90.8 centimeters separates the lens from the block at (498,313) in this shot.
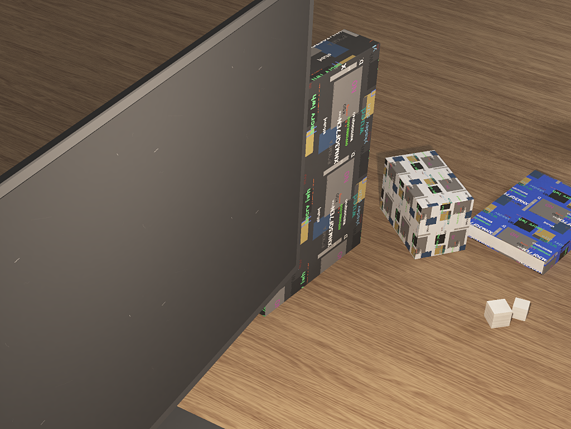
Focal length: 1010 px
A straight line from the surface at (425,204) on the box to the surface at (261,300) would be 22.5 centimeters long.
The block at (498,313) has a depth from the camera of 90.8 centimeters.
